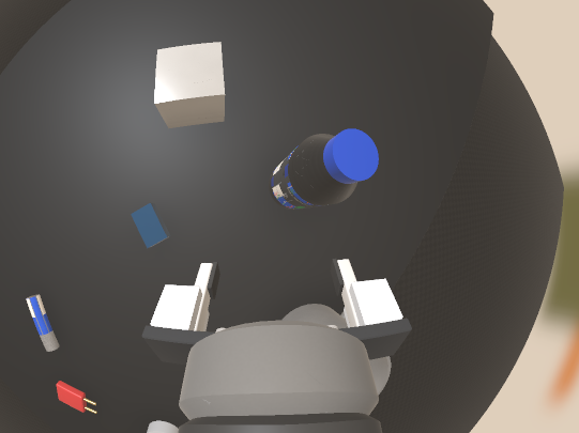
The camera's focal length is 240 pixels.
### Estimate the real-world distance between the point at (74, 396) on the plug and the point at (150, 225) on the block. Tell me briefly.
That's roughly 27.5 cm.

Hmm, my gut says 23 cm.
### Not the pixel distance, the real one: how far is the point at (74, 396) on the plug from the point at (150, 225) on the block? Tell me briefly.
27.5 cm

